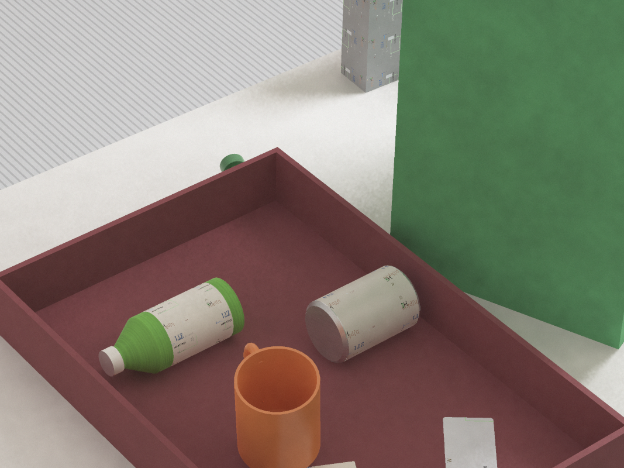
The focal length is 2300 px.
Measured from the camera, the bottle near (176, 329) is 2.5 metres away.
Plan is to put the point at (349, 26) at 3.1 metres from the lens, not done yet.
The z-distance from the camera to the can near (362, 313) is 2.5 metres.
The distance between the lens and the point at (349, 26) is 2.9 metres.
